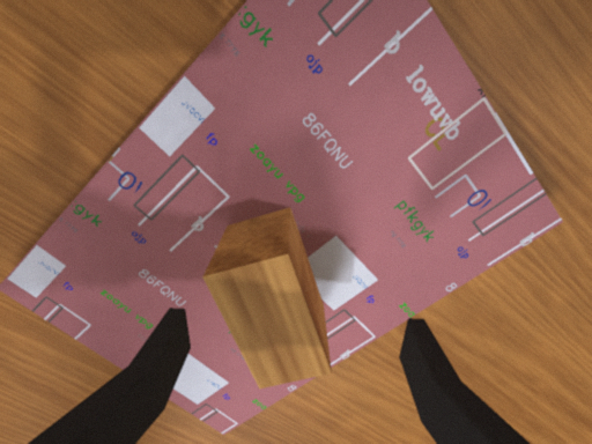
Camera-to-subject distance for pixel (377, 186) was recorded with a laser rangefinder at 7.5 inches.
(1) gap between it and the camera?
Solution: 7.5 inches
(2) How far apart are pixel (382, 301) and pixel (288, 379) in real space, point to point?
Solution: about 3.5 inches
